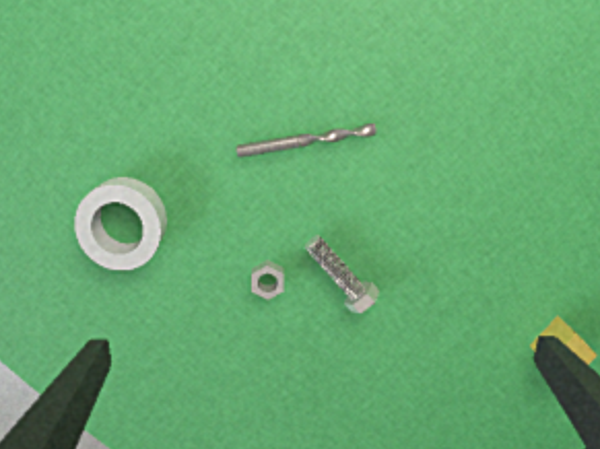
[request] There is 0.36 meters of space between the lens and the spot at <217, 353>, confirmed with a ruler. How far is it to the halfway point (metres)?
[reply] 0.18 meters
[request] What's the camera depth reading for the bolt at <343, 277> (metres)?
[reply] about 0.331 meters
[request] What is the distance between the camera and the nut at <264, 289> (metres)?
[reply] about 0.34 meters
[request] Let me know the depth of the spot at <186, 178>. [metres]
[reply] about 0.324 meters
